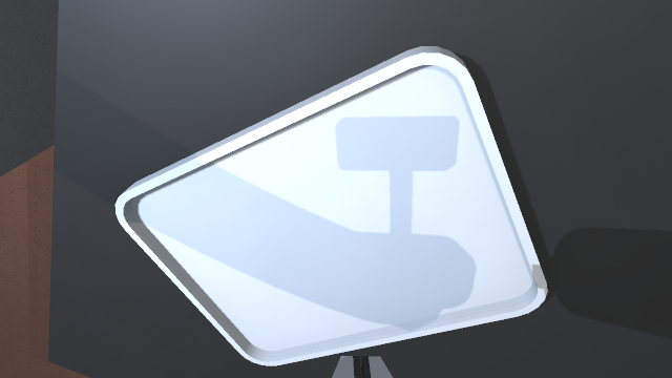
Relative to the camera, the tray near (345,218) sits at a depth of 12.3 inches.
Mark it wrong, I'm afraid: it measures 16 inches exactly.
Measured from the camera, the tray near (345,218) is 16 inches away.
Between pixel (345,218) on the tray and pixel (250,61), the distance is 6.9 inches.
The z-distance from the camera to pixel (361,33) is 12.3 inches.
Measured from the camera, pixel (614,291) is 16.1 inches away.
